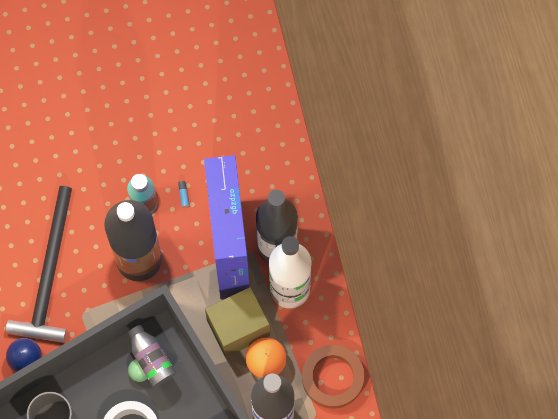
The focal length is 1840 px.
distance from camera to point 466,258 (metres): 4.4
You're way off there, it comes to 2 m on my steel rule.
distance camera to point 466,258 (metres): 2
